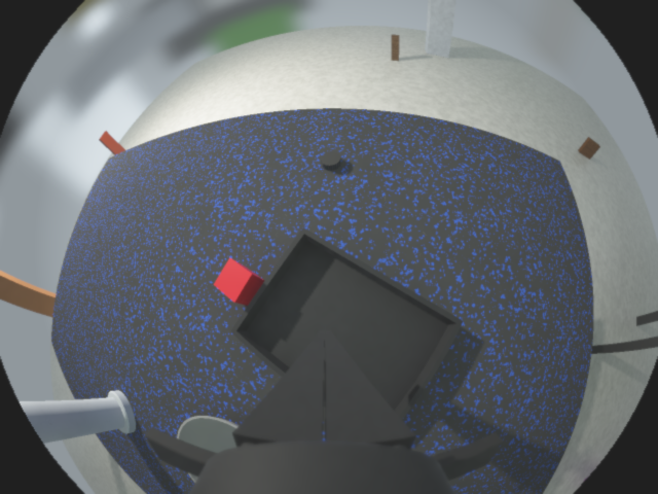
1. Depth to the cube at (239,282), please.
8.4 inches
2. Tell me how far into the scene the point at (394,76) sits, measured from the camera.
55.2 inches
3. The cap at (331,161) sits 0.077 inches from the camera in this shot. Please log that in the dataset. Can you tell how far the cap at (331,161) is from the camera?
0.077 inches can't be right. It looks like about 11.2 inches.
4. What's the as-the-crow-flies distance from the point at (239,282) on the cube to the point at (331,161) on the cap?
7.9 inches
